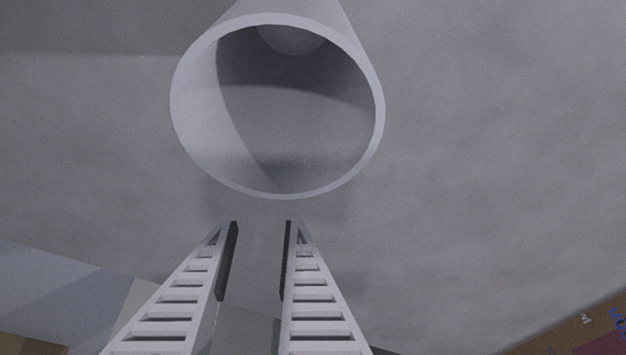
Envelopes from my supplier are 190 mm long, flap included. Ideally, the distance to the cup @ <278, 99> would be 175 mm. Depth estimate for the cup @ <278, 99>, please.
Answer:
about 185 mm
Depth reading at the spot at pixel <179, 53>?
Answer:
about 220 mm
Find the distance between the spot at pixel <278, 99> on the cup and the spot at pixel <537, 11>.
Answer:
about 148 mm
